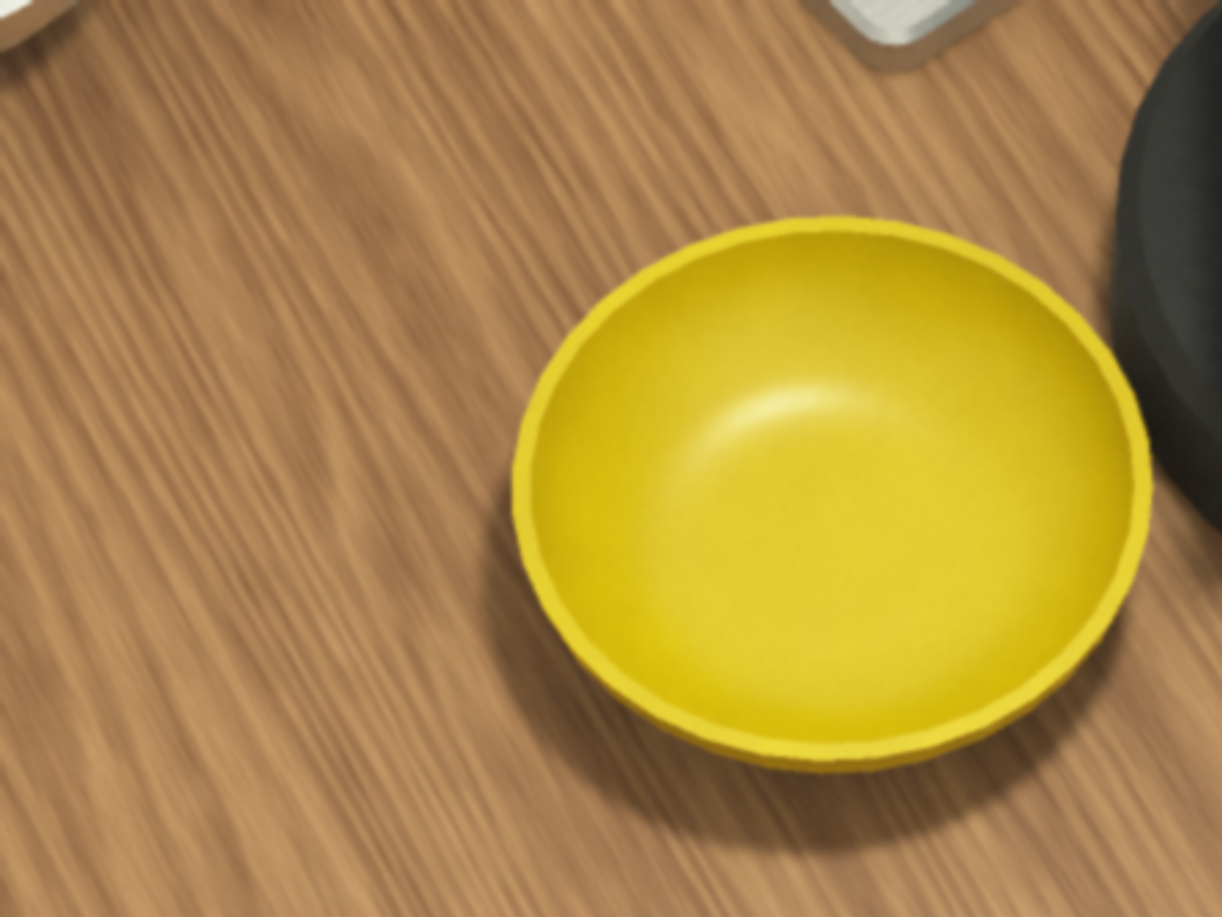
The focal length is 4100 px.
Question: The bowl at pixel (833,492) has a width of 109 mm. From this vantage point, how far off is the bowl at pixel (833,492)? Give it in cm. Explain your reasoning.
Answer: Actual size = 10.9 cm (from the question)
Edge pixels: (514, 493), (1149, 493)
Apparent size = 1149 - 514 = 635 px
Distance from the camera = focal length × actual size / apparent size = 4100 × 10.9 / 635 = 70.4 cm
